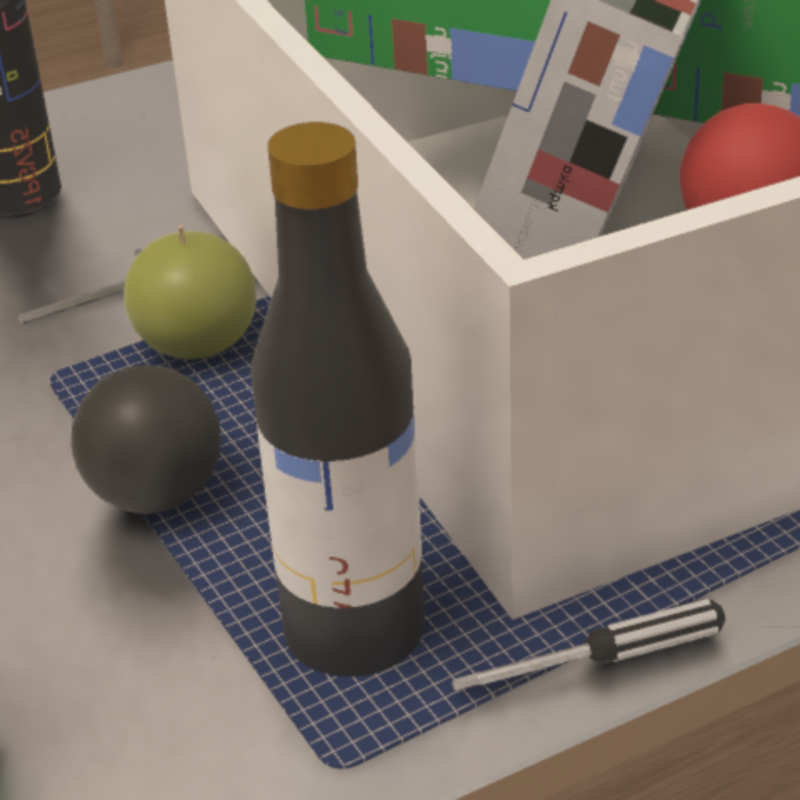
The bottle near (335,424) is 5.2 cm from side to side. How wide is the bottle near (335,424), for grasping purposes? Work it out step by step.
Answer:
Real size ≈ 5.2 cm (given)
Answer: 5.2 cm
